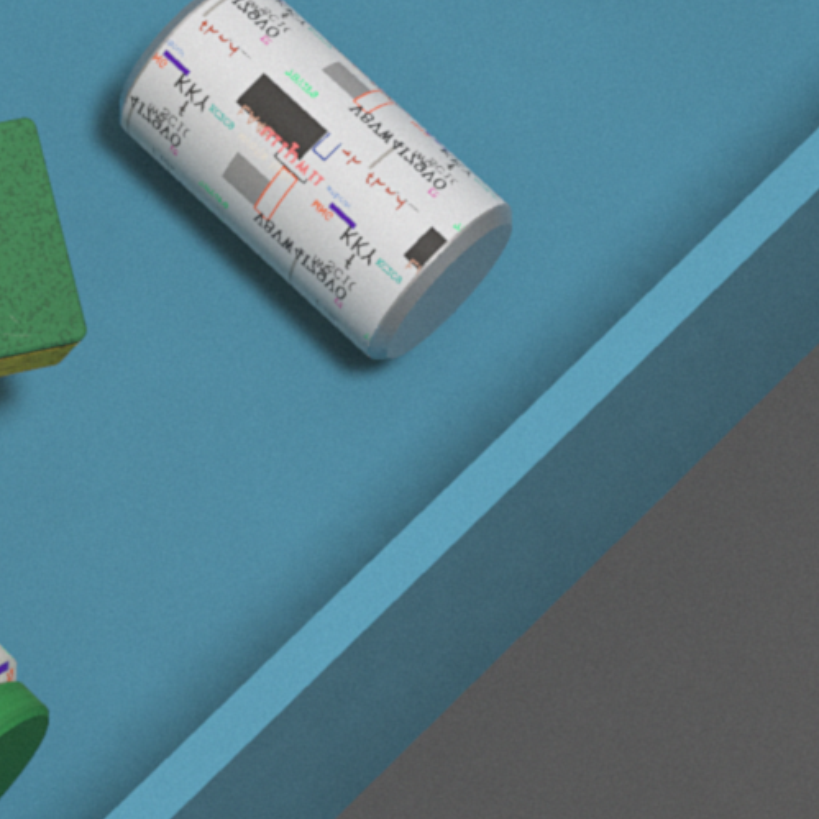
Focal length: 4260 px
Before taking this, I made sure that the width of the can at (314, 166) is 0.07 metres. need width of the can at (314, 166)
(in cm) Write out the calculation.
True size ≈ 7.0 cm (your figure)
There's nothing to calculate: the width is 7.0 cm.
